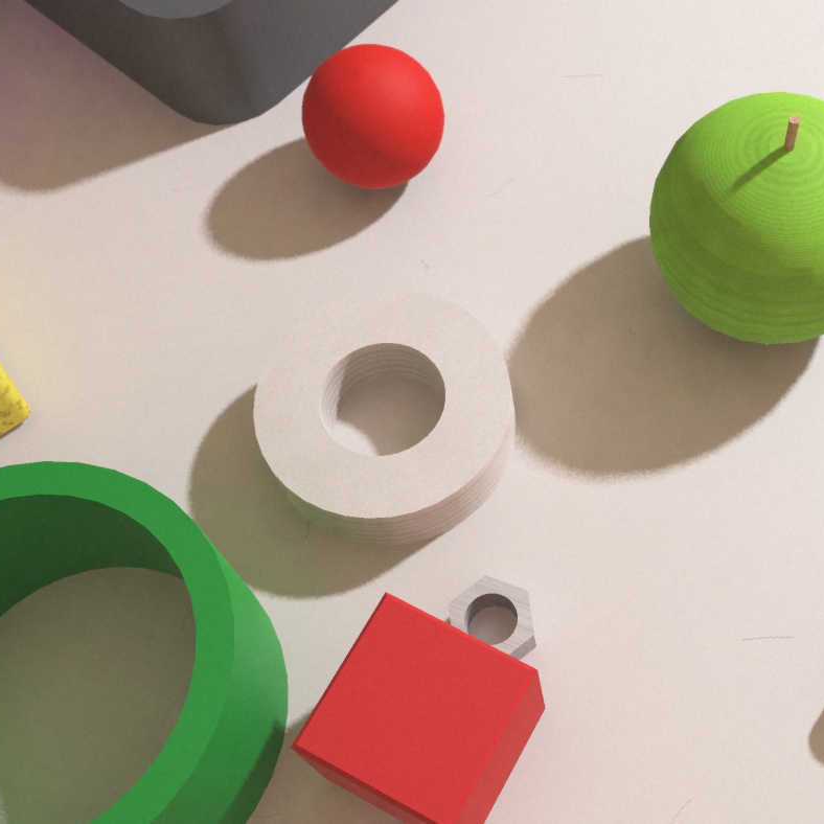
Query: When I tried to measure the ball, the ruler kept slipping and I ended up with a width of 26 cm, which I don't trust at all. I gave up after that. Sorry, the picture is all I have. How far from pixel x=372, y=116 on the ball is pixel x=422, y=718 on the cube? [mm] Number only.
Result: 162
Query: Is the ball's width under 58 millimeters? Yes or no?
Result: Yes
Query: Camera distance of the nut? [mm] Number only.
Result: 304
